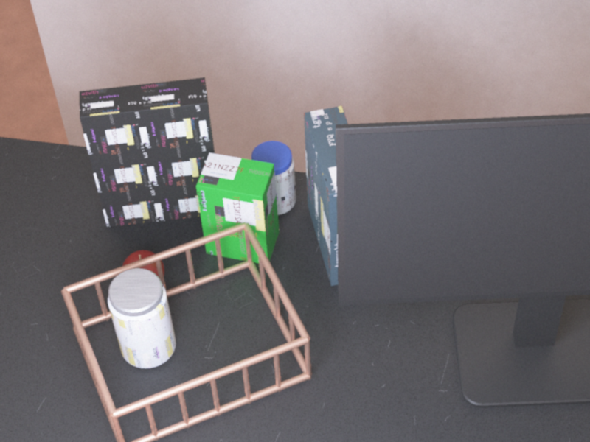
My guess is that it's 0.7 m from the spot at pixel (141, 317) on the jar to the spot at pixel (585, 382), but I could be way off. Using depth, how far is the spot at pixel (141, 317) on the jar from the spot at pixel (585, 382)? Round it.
0.6 m.
